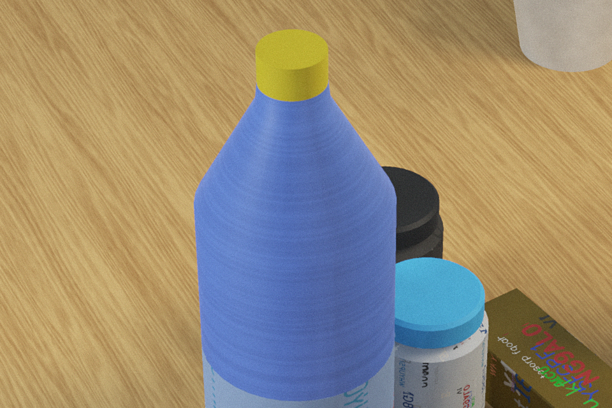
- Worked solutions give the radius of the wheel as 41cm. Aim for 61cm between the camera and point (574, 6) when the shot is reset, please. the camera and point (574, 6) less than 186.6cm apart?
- yes
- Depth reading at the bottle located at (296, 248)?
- roughly 90.7cm
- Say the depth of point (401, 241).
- roughly 112.6cm
